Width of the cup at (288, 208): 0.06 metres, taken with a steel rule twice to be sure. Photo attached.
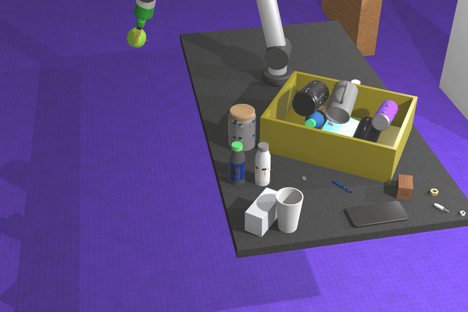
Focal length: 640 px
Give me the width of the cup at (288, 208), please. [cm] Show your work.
True size = 6.0 cm (as stated)
So the width is 6.0 cm.
